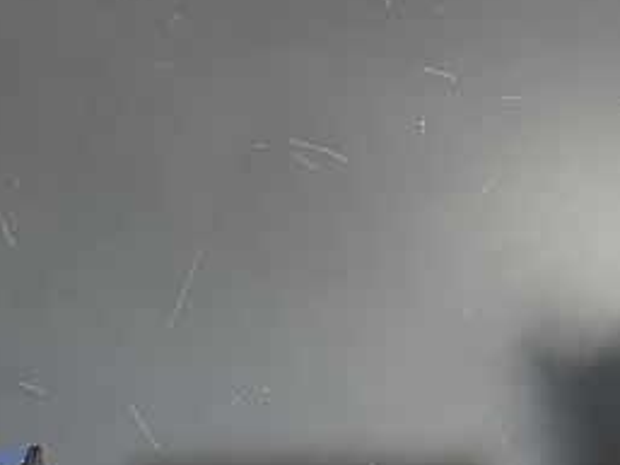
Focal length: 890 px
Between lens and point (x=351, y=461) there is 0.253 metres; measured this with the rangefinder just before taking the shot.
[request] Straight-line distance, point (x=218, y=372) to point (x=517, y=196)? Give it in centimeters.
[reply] 9.1
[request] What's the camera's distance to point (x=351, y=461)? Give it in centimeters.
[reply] 25.3
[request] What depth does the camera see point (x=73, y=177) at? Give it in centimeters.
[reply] 21.4
